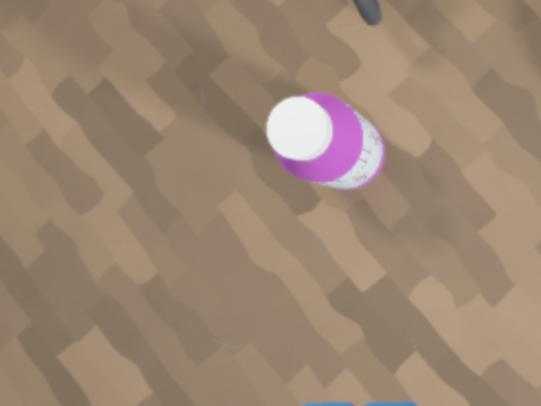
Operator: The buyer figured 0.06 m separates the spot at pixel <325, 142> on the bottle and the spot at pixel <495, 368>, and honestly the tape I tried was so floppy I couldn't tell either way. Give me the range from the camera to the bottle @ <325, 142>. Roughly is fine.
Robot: Approximately 0.41 m
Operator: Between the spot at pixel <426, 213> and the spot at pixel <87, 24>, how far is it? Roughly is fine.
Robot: Approximately 0.27 m
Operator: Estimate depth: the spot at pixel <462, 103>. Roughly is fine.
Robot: Approximately 0.52 m
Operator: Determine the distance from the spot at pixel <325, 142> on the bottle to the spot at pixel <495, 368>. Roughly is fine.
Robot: Approximately 0.2 m
